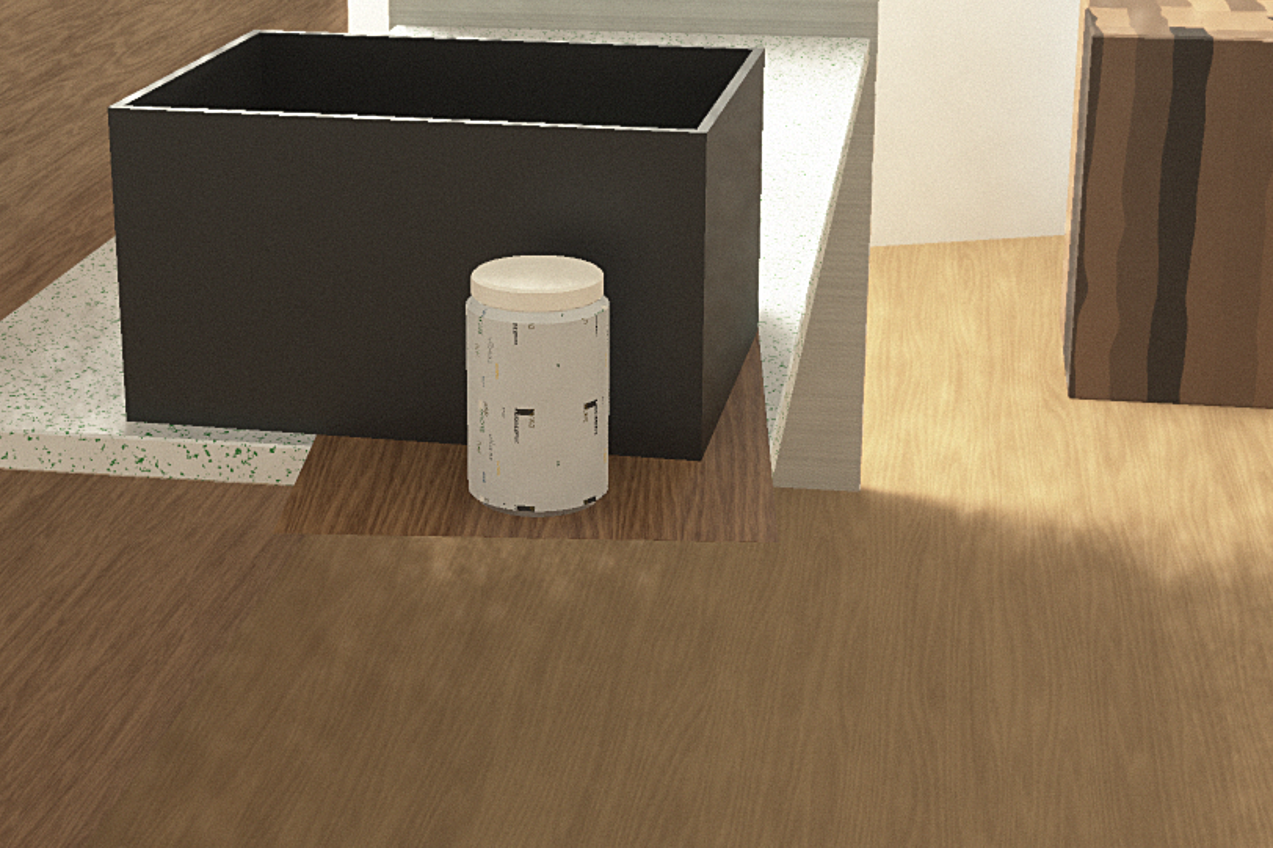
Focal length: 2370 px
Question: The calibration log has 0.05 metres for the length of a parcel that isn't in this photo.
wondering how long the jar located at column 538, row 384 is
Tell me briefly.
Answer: It's about 0.16 metres long.

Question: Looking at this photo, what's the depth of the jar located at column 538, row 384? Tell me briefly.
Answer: It's roughly 1.43 metres from the lens.

